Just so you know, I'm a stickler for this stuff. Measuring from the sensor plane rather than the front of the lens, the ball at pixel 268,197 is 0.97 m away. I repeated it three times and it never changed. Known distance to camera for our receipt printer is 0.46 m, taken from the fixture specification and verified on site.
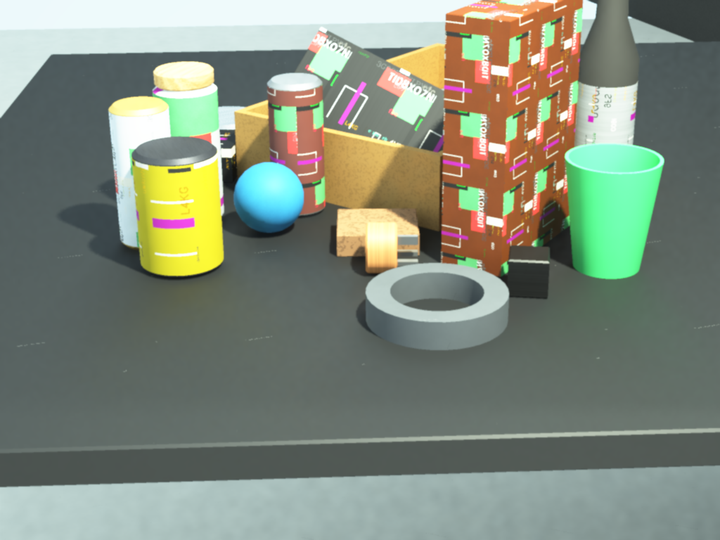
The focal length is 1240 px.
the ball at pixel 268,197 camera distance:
0.97 m.
